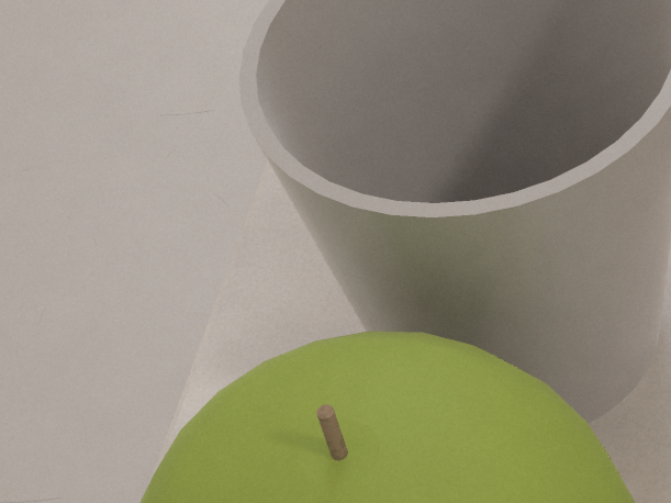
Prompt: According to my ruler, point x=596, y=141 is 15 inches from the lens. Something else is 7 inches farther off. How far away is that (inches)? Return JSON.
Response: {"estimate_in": 22}

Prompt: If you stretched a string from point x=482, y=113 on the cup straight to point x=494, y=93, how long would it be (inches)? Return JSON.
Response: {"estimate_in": 0.2}

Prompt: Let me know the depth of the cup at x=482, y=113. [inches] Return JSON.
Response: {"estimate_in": 15.2}

